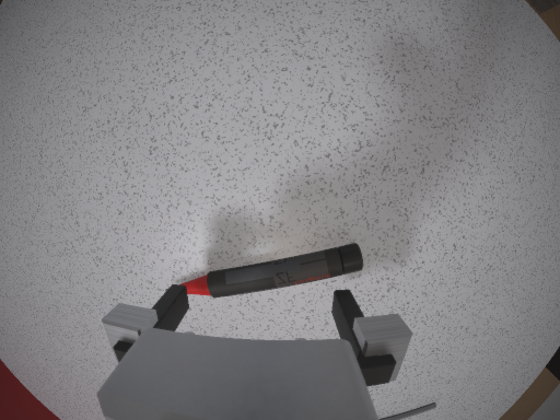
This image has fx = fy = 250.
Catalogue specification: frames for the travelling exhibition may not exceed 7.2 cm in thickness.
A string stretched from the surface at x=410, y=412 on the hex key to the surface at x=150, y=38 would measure 39.6 cm.
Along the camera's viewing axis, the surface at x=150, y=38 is 12.6 cm out.
